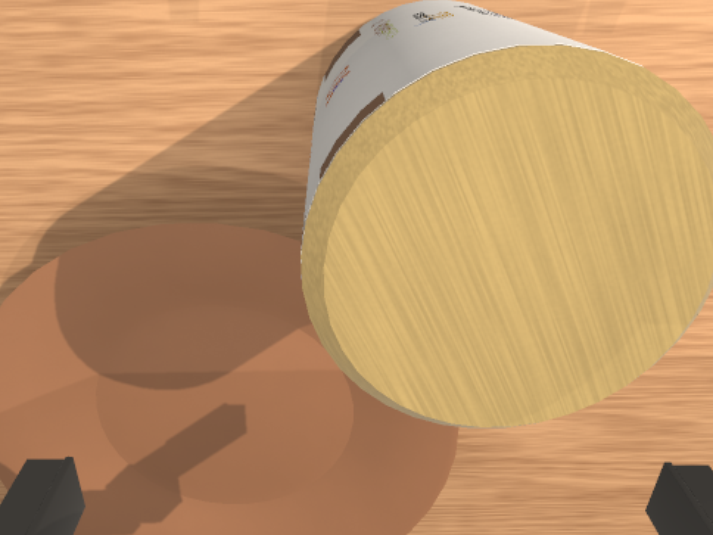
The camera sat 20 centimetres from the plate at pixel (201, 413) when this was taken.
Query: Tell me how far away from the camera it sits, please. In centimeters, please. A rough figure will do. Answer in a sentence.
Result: The camera is 20 centimetres from the plate at pixel (201, 413).
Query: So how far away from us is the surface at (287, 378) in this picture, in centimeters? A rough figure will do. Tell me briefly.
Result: 19 centimetres.
